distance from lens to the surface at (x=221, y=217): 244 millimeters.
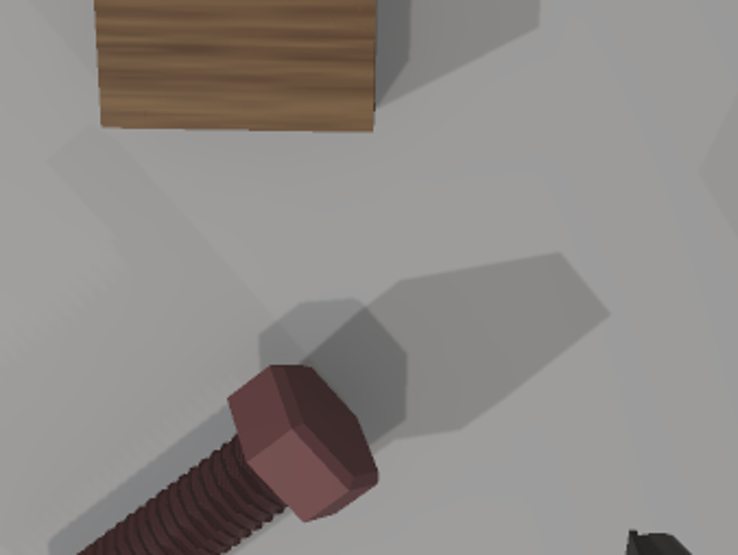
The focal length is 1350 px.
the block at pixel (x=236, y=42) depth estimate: 217 millimeters
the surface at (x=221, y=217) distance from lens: 244 millimeters
